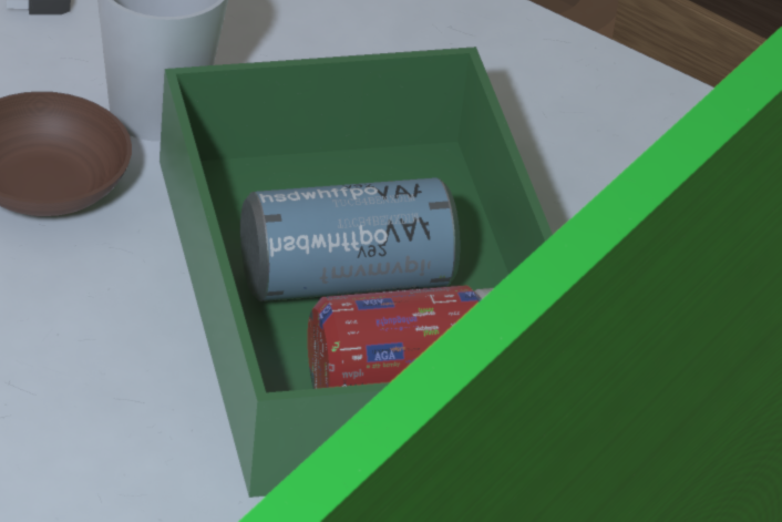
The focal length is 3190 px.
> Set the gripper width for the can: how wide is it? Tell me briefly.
Maybe 0.2 feet.
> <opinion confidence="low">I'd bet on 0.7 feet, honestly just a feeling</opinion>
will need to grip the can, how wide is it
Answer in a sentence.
It measures about 0.2 feet.
